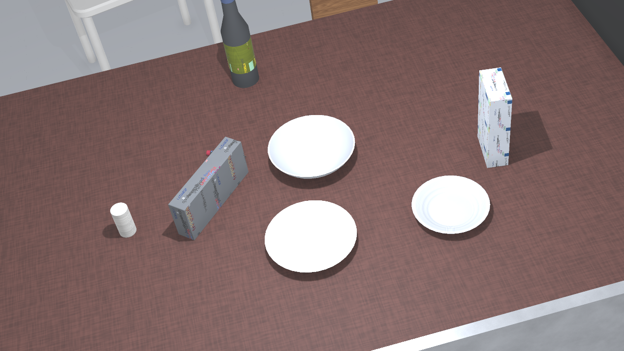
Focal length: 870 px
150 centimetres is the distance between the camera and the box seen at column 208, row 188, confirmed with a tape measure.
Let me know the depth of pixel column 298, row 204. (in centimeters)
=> 151
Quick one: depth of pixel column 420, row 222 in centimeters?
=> 145
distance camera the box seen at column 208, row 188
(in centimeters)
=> 150
